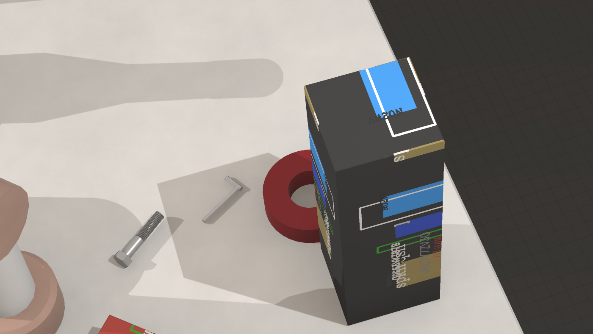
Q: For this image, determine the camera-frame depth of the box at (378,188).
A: Around 93.3cm.
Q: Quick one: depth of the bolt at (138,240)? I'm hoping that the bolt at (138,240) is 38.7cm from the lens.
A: Around 111.4cm.
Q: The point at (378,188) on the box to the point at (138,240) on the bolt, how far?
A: Around 24.9cm.
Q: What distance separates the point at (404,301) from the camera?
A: Around 107cm.
